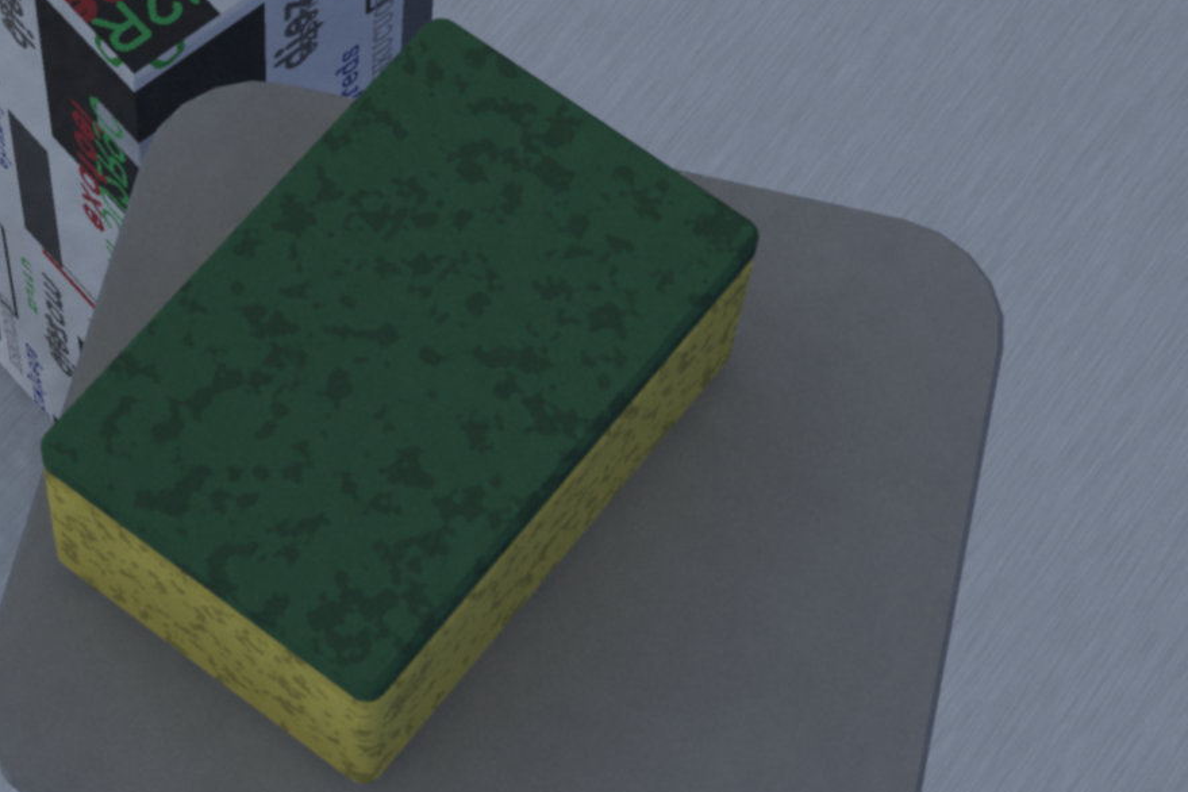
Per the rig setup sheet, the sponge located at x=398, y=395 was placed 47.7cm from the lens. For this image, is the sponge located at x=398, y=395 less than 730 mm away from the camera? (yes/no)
yes
